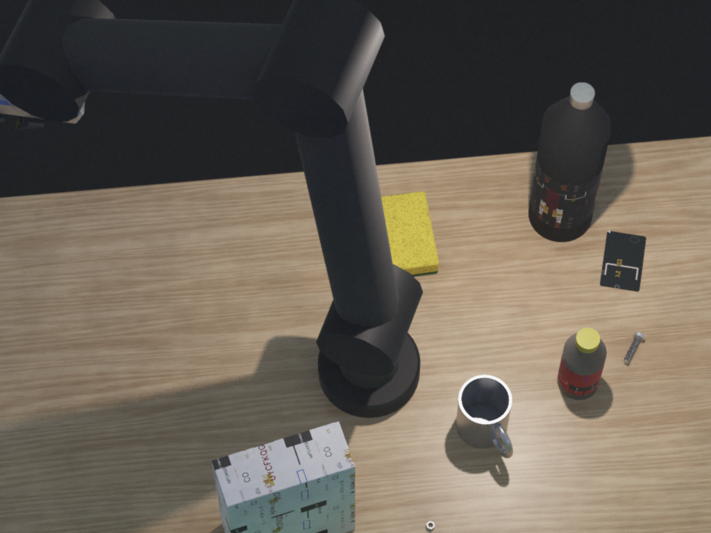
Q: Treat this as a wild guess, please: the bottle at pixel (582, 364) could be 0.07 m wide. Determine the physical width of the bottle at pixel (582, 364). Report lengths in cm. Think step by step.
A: Distance ~ 259.8 cm
Edge pixels: (561, 358), (602, 368)
Size in the image = sqrt((602 - 561)**2 + (368 - 358)**2) = 42 px
Focal length ~ 2040 px
Actual size = distance * size in the image / focal length = 259.8 * 42 / 2040 = 5.3 cm
